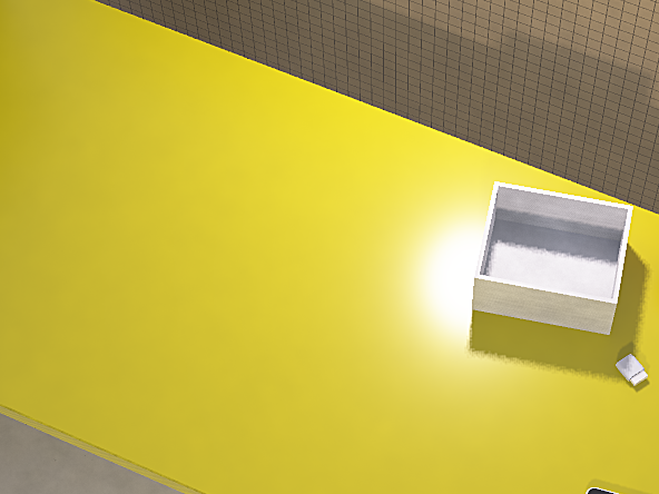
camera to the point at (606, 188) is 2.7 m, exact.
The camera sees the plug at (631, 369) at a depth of 2.16 m.
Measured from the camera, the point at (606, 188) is 2.7 m away.
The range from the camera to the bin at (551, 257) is 2.25 m.
